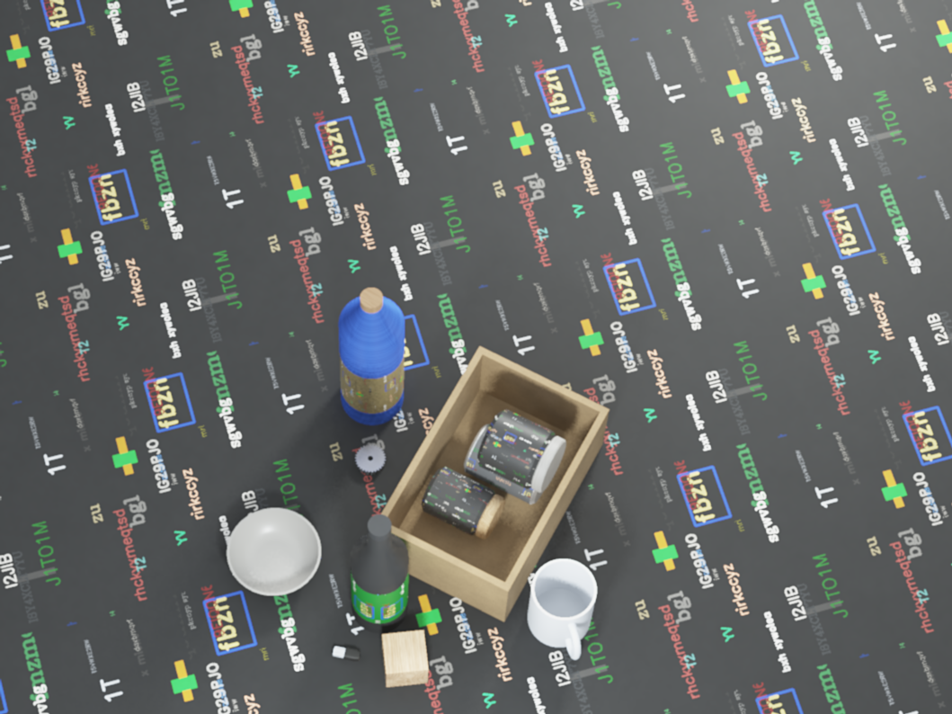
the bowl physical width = 0.13 meters.
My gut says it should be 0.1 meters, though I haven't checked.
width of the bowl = 0.13 meters.
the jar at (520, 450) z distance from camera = 3.47 meters.
